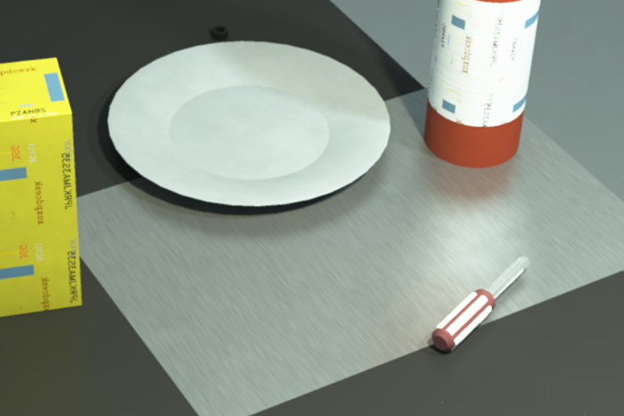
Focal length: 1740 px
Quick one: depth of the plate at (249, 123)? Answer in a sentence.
The depth is 1.381 m.
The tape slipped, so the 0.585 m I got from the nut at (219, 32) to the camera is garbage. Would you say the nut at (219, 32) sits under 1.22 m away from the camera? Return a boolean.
False
